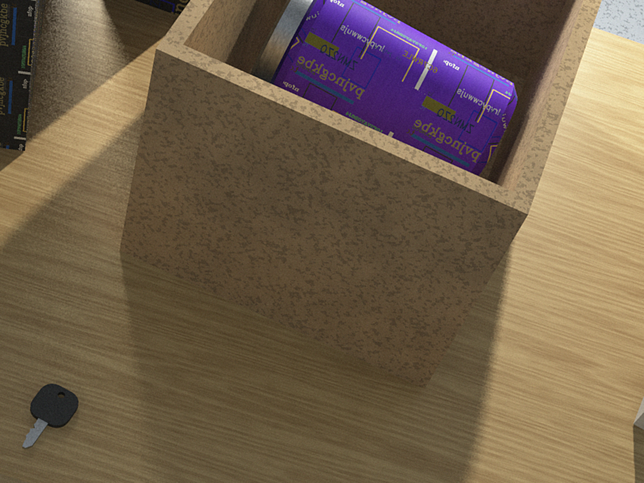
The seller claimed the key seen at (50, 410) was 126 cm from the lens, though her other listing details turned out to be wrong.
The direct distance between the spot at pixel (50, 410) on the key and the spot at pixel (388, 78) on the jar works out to 26 cm.
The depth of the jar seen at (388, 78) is 70 cm.
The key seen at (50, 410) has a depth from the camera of 66 cm.
